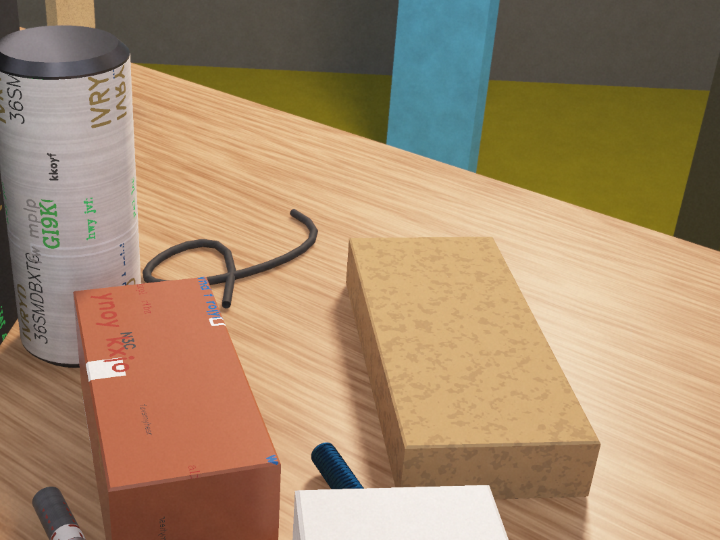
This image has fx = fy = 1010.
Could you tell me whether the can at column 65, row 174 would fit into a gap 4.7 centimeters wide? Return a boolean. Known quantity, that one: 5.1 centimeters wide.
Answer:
False
